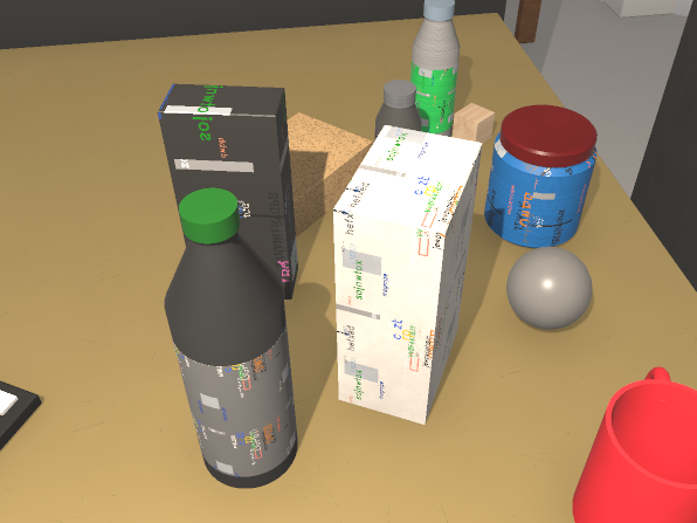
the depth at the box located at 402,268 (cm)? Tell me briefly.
Measured from the camera, the box located at 402,268 is 43.7 centimetres away.

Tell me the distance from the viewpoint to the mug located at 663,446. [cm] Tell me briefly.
The range from the camera to the mug located at 663,446 is 47 centimetres.

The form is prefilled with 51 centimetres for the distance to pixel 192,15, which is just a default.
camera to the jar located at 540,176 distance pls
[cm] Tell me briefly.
The depth of the jar located at 540,176 is 61.4 centimetres.

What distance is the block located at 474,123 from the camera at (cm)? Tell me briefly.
The camera sees the block located at 474,123 at a depth of 77.9 centimetres.

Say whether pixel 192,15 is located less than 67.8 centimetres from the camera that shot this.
no

